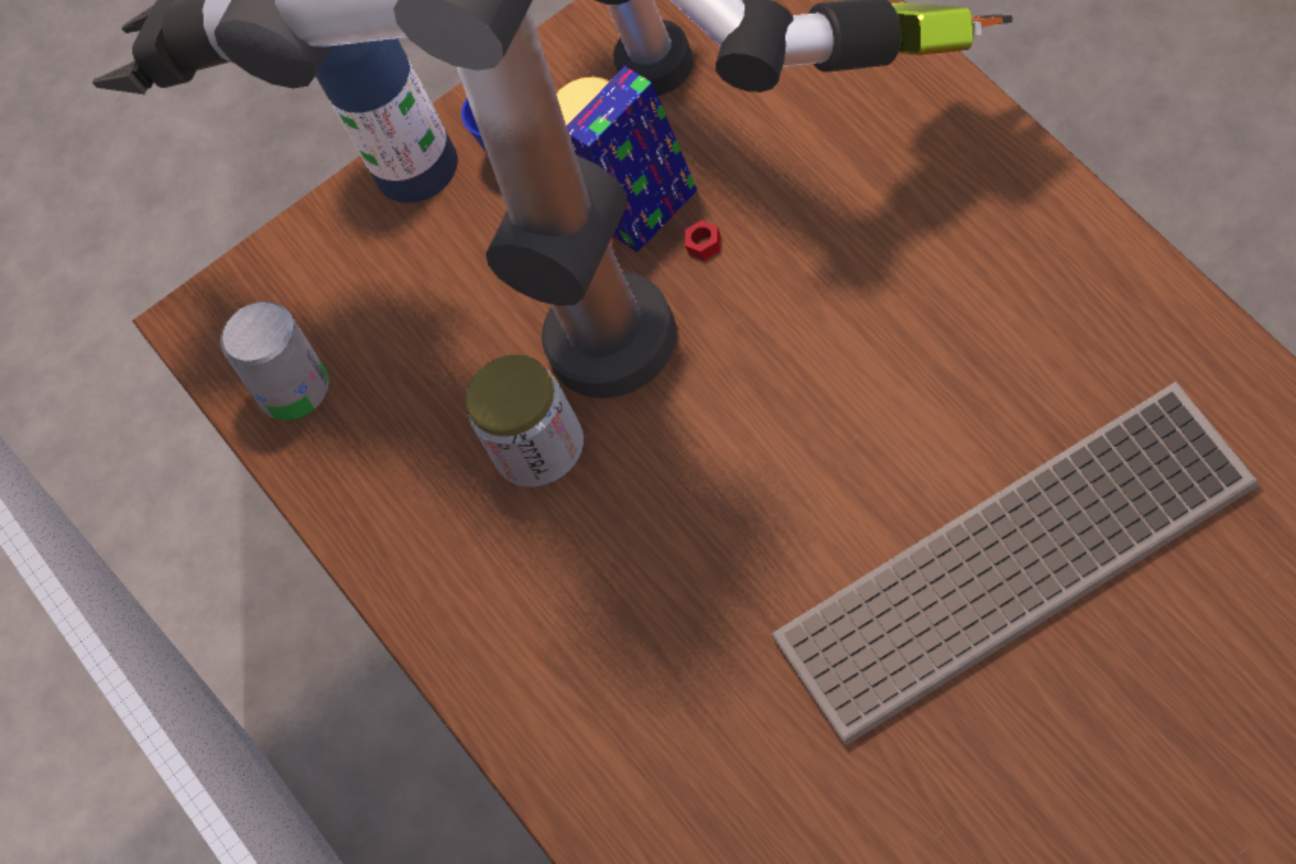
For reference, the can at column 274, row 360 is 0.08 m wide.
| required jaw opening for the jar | 0.1 m |
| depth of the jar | 3.3 m |
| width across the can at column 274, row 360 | 0.08 m |
